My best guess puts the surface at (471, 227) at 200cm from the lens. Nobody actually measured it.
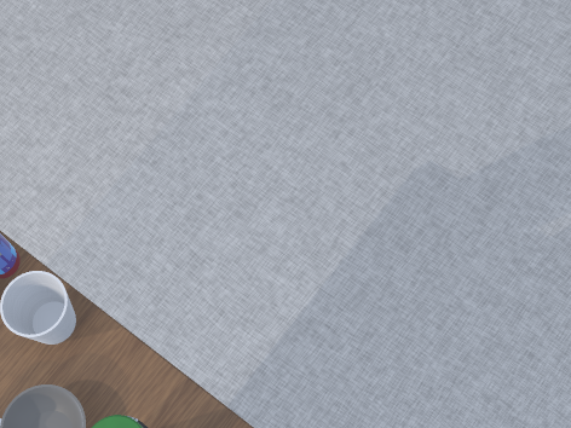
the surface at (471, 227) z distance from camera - 209cm
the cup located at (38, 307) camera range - 143cm
